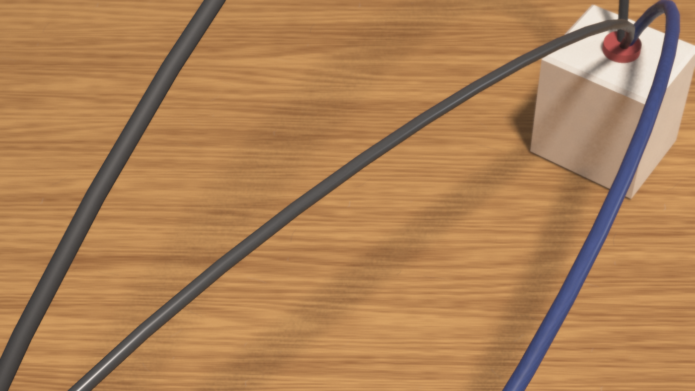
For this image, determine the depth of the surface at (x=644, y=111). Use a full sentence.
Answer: In camera coordinates, the surface at (x=644, y=111) has a depth of 444 mm.
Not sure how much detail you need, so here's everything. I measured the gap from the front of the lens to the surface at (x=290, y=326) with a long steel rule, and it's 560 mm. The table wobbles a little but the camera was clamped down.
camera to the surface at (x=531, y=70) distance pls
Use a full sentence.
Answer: Along the camera's viewing axis, the surface at (x=531, y=70) is 675 mm out.
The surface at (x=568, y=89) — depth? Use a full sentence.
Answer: The range from the camera to the surface at (x=568, y=89) is 582 mm.
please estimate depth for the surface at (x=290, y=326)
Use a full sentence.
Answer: The distance between the lens and the surface at (x=290, y=326) is 560 mm.
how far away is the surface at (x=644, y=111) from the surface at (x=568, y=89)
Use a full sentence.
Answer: A string stretched from the surface at (x=568, y=89) to the surface at (x=644, y=111) would measure 142 mm.
